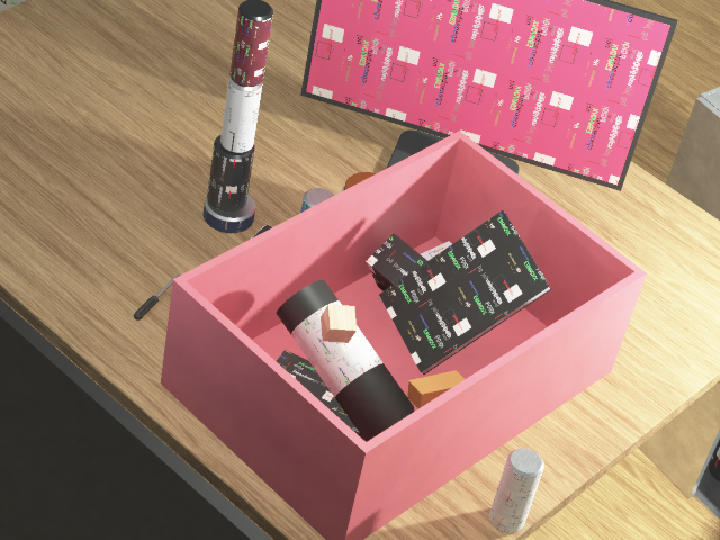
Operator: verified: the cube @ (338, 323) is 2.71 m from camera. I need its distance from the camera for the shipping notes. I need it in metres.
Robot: 2.71 m.
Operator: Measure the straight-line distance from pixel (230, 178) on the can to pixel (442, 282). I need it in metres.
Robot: ~0.4 m.
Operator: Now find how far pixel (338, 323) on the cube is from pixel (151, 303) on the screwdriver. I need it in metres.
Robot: ~0.37 m.
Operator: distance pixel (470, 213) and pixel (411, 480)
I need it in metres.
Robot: ~0.58 m.
